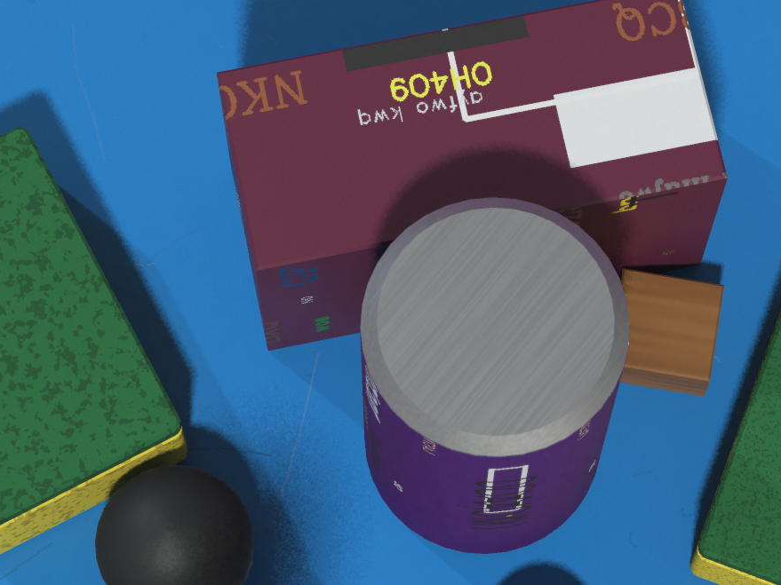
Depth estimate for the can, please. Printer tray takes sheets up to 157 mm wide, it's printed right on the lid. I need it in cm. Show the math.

Actual size ≈ 6.3 cm
Endpoints: (361, 343), (612, 406)
Apparent size = sqrt((612 - 361)^2 + (406 - 343)^2) = 259 px
Focal length ≈ 3050 px
Depth = focal length * actual size / apparent size = 3050 * 6.3 / 259 = 74.2 cm
